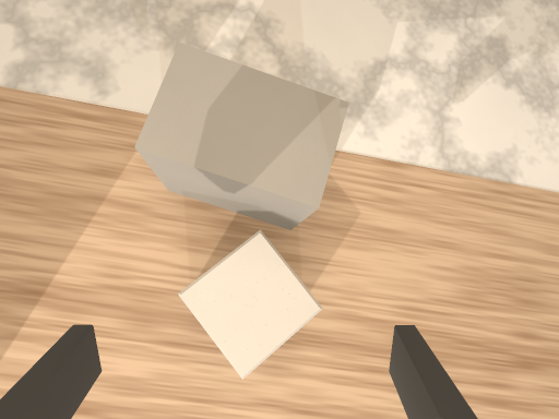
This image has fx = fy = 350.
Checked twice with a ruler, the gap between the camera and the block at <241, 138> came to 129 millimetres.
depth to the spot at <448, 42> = 229 millimetres
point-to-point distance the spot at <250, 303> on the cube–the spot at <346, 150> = 111 millimetres
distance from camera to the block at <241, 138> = 129 millimetres
